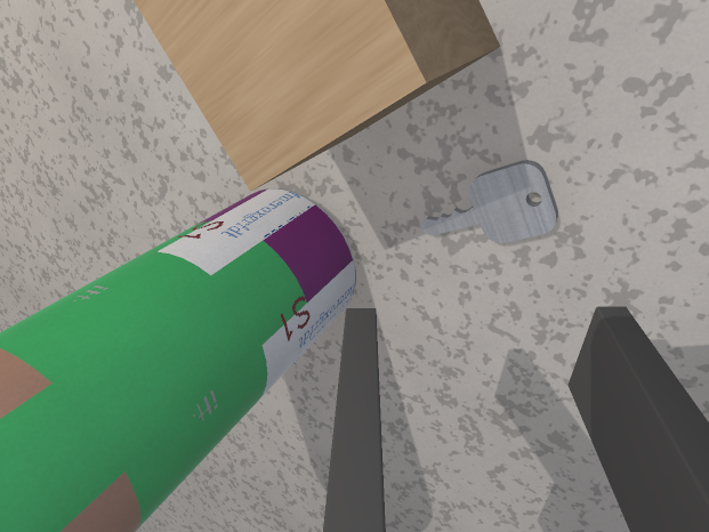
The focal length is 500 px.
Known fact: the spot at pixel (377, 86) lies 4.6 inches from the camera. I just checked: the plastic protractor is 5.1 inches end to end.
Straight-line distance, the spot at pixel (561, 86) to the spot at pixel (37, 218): 13.5 inches.
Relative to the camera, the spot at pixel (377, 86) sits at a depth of 4.6 inches.
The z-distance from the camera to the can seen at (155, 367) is 5.5 inches.
